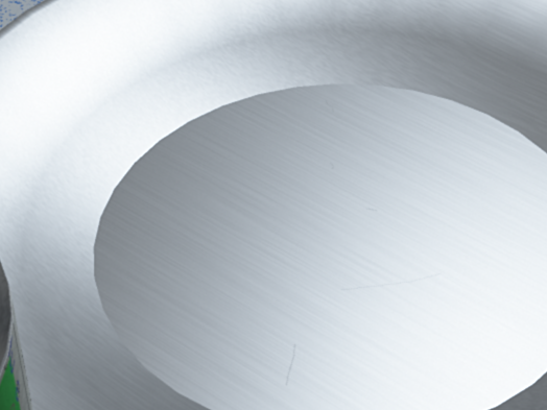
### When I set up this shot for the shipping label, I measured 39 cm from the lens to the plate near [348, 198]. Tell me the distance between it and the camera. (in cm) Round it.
39 cm.

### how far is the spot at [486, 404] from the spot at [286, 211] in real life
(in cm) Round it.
7 cm.

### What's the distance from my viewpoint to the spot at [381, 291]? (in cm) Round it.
37 cm.

